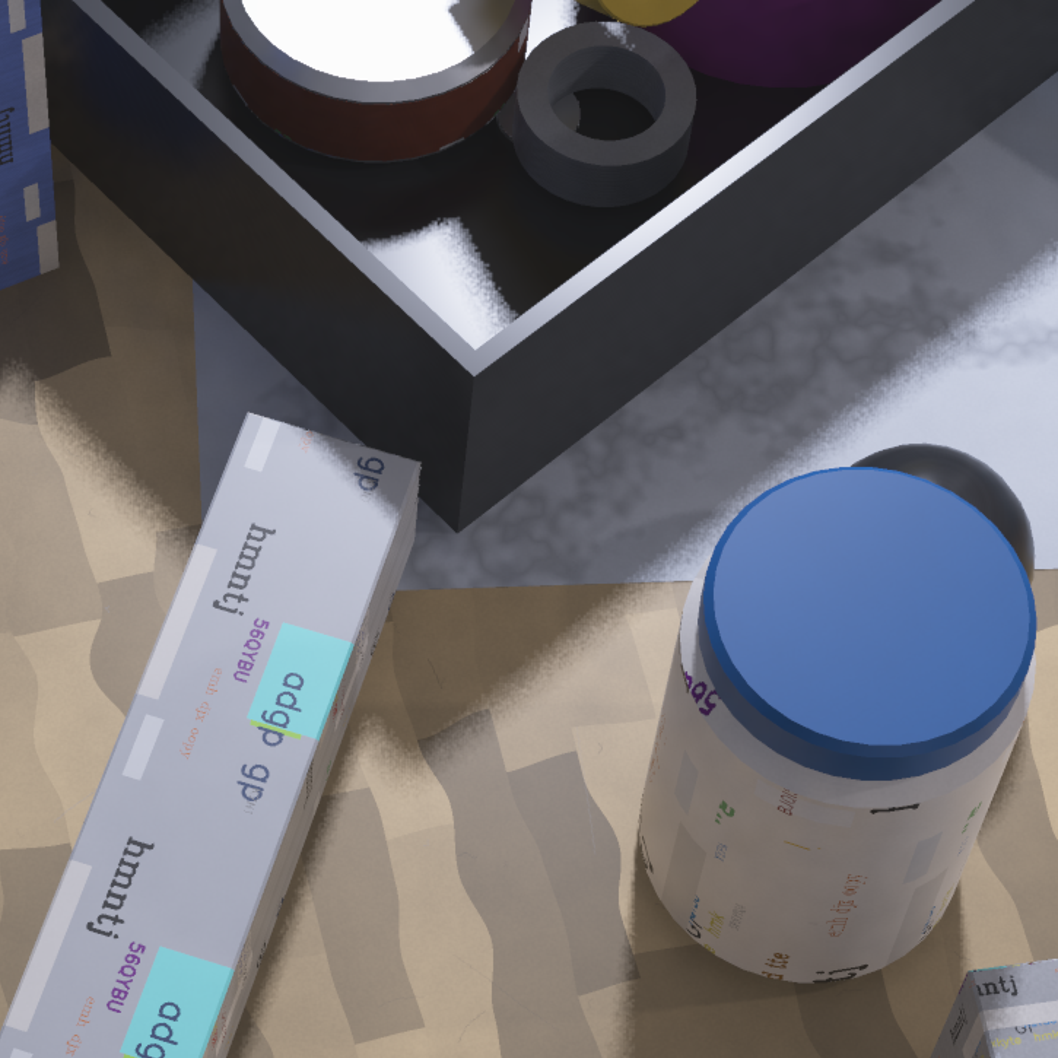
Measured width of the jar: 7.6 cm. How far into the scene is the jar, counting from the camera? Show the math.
Real span ≈ 7.6 cm (from the question)
Edges: (670, 669), (998, 779)
Apparent span = √((998 - 670)² + (779 - 669)²) = 346 px
Focal length ≈ 3660 px
Depth = focal length · real span / apparent span = 3660 · 7.6 / 346 = 80.4 cm
